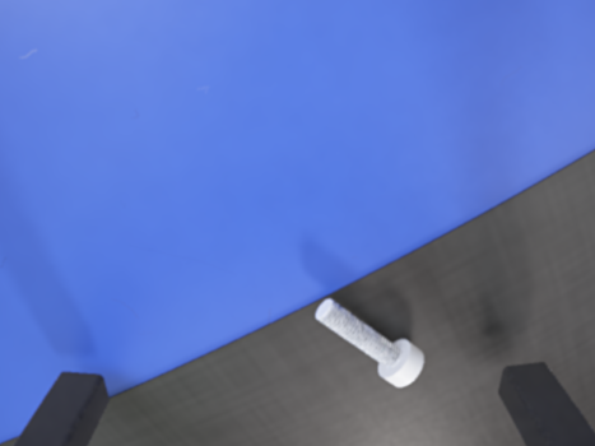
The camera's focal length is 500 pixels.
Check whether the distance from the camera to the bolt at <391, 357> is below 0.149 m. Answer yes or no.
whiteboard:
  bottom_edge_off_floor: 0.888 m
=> yes
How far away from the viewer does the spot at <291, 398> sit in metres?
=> 0.134 m
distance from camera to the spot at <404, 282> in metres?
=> 0.122 m
